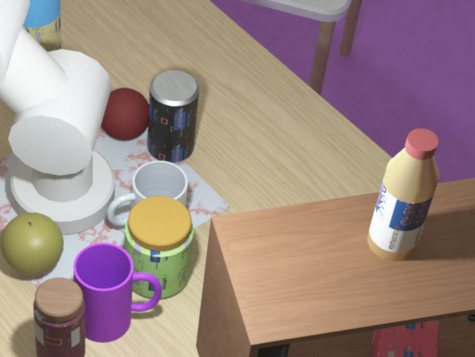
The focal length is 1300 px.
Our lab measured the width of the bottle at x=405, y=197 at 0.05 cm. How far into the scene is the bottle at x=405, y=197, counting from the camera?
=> Close to 1.31 m.
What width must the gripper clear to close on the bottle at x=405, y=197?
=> Roughly 0.05 m. The 0.05 cm figure must have the wrong number or unit.
